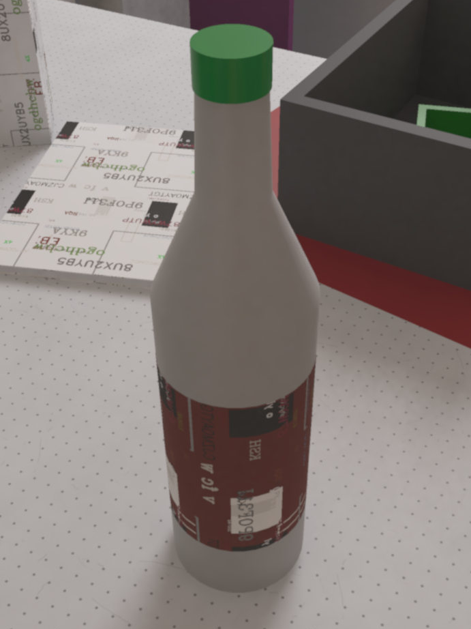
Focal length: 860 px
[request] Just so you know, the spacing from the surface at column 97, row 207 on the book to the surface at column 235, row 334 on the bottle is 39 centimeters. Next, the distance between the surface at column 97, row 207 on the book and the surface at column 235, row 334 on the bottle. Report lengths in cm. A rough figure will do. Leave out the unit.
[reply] 39
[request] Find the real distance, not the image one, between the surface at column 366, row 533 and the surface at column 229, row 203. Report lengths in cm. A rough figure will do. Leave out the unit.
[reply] 23
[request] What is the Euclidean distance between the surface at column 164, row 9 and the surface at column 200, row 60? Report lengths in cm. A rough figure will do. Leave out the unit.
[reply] 195
